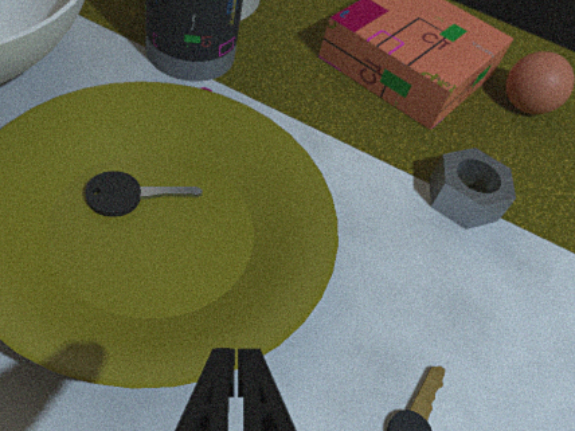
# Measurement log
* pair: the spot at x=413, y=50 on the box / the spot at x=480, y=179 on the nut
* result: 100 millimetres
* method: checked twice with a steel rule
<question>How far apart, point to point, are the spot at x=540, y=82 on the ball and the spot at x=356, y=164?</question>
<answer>Approx. 144 millimetres.</answer>
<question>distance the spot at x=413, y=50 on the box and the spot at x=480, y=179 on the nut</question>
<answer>100 millimetres.</answer>
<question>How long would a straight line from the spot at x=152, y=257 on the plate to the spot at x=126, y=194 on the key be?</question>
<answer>Approx. 41 millimetres.</answer>
